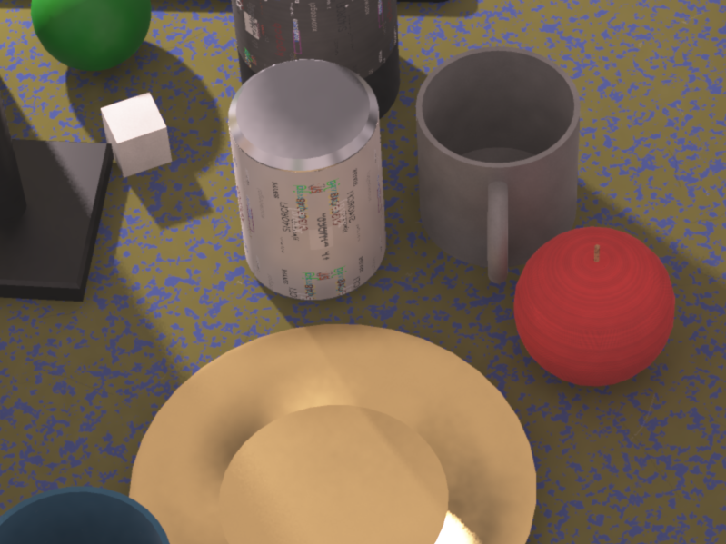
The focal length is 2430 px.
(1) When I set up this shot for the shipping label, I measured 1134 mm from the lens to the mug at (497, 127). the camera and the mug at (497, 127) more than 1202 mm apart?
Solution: No
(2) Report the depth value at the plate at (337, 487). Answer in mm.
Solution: 1029 mm
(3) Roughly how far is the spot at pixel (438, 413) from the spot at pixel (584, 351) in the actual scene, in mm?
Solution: 71 mm
